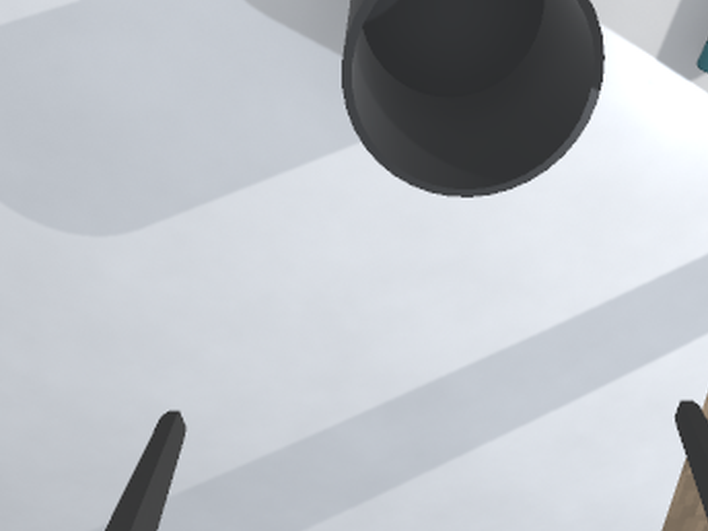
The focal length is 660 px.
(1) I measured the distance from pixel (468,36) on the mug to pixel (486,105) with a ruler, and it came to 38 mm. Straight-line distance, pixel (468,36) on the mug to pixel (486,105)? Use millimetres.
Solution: 38 mm
